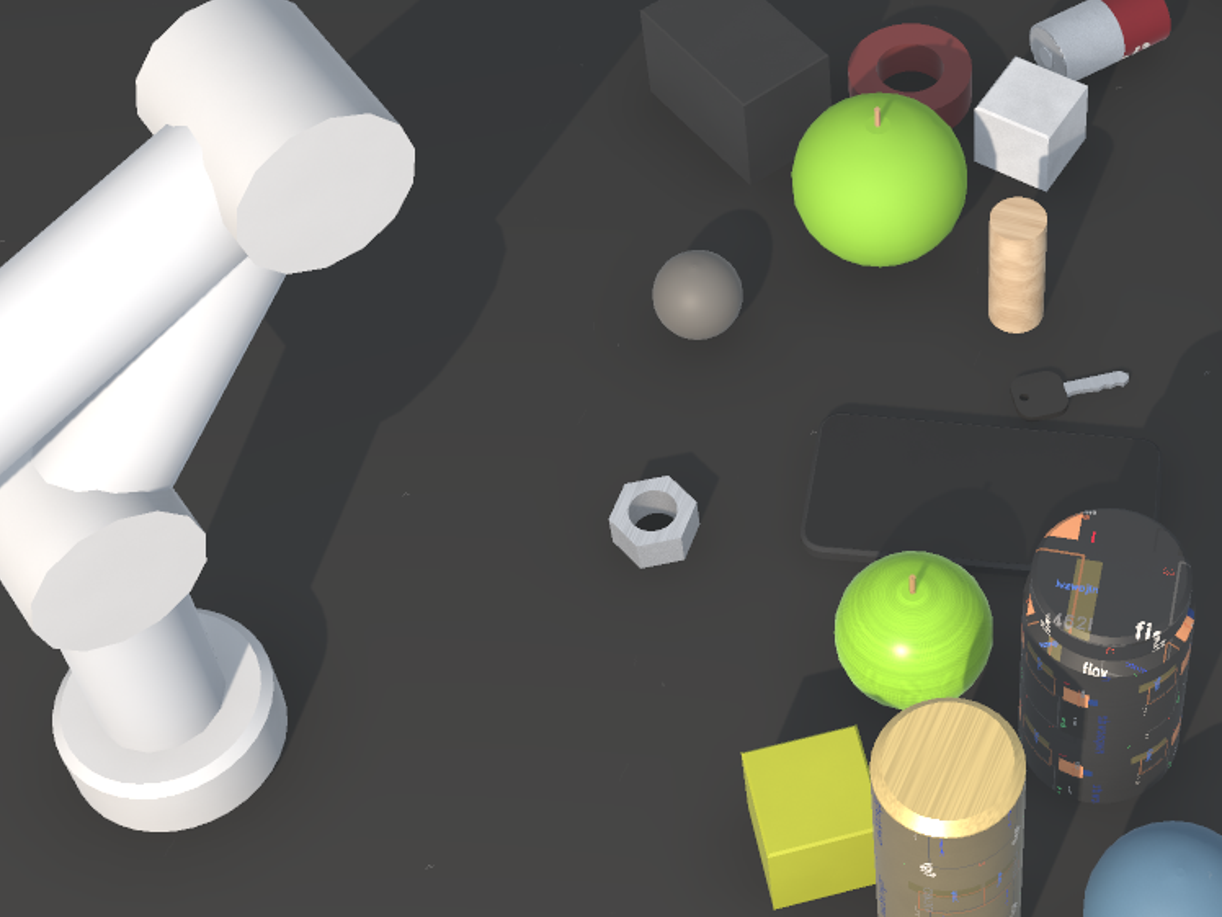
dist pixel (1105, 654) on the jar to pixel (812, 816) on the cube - 5.1 in
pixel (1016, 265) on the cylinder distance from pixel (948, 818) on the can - 12.6 in
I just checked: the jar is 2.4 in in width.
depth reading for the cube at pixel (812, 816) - 37.9 in
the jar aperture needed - 2.4 in
